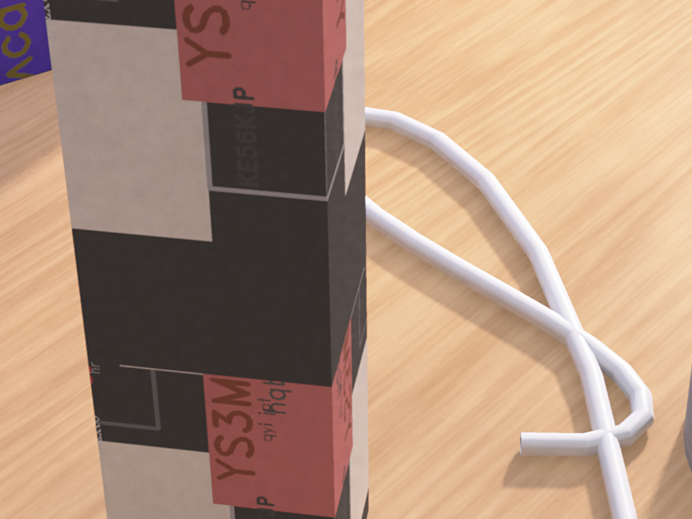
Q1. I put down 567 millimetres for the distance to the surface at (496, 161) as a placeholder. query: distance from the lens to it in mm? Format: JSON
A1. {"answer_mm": 522}

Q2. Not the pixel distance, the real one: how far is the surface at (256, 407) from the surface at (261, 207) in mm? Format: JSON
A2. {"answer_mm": 45}

